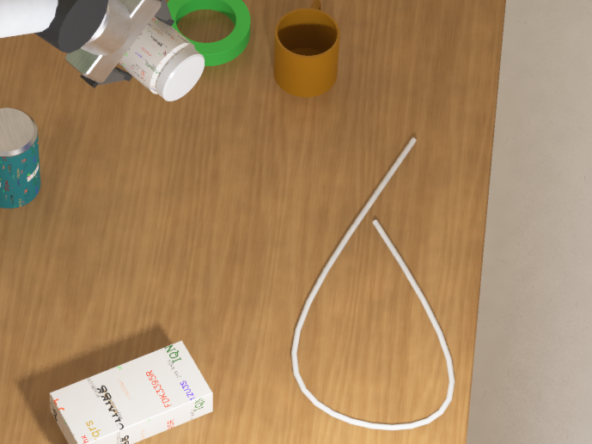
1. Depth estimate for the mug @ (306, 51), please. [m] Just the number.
3.82
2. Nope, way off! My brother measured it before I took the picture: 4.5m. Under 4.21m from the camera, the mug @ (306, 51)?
no
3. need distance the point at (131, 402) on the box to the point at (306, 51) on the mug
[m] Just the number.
0.69
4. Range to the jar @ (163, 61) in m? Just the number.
4.05
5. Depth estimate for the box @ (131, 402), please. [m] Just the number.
4.07
